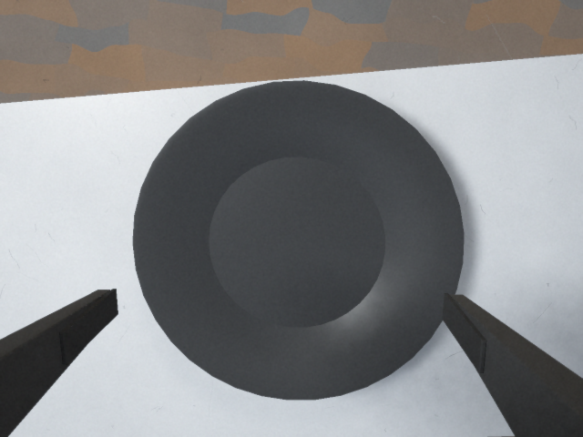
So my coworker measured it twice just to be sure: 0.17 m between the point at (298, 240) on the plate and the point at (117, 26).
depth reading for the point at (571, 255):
0.288 m
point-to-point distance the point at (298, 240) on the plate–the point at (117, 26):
0.17 m
